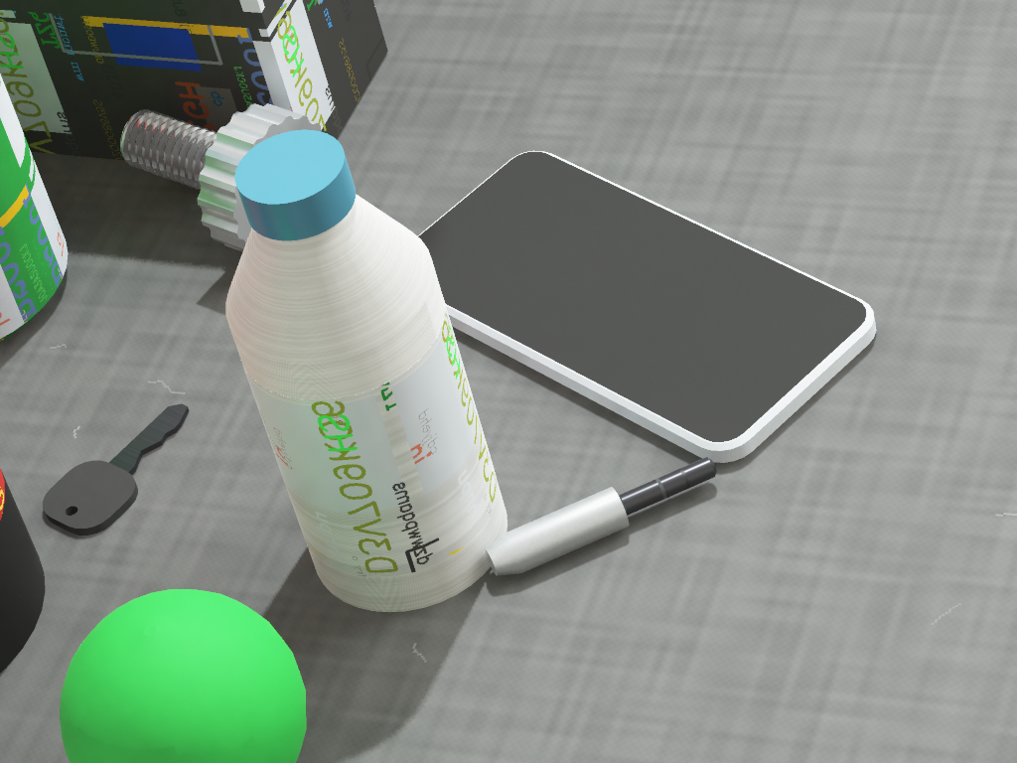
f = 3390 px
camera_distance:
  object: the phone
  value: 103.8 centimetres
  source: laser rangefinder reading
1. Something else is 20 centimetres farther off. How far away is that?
123.8 centimetres
